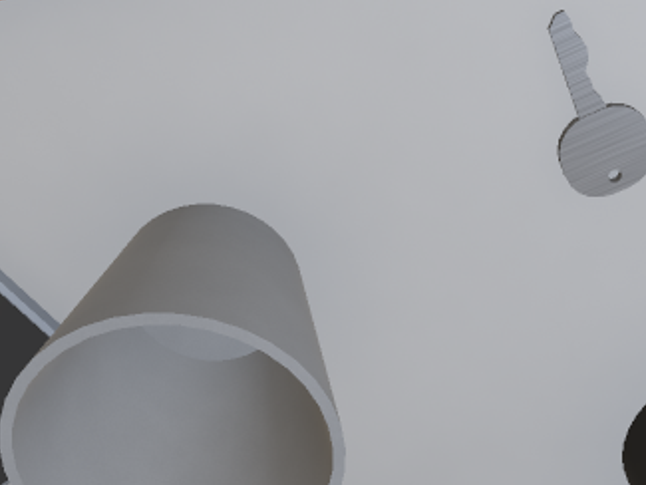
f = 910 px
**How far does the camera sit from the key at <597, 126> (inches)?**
10 in

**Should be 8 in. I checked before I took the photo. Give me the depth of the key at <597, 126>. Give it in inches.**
8 in

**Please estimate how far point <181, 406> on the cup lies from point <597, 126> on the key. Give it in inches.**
5 in

